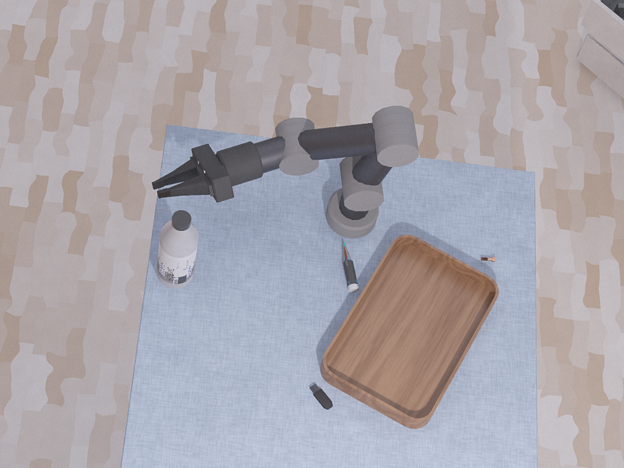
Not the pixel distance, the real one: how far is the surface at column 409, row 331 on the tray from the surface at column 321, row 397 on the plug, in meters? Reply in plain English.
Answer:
In the real scene, the surface at column 409, row 331 on the tray and the surface at column 321, row 397 on the plug are separated by 0.2 metres, point to point.
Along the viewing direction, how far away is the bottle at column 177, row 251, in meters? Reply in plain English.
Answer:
In camera coordinates, the bottle at column 177, row 251 has a depth of 2.42 metres.
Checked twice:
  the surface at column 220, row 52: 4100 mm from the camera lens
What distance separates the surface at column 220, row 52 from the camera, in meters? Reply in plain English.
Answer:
The z-distance from the camera to the surface at column 220, row 52 is 4.1 metres.
